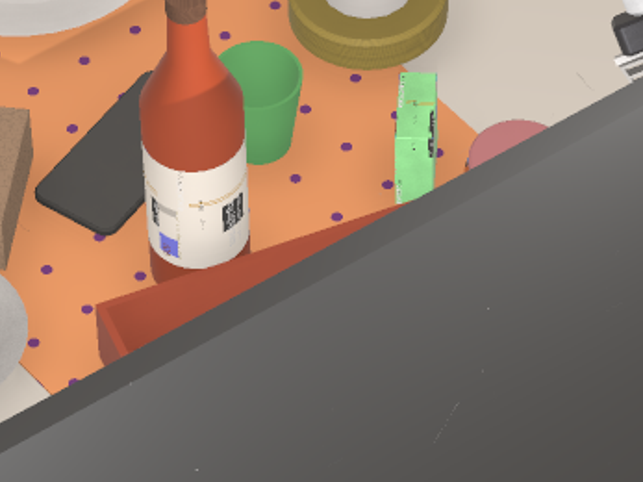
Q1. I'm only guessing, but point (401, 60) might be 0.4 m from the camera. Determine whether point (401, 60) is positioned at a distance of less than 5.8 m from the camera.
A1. yes

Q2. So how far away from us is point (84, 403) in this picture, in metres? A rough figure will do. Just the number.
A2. 3.2

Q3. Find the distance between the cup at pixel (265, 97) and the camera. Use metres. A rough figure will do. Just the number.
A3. 4

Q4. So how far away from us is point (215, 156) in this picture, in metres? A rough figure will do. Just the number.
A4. 3.8

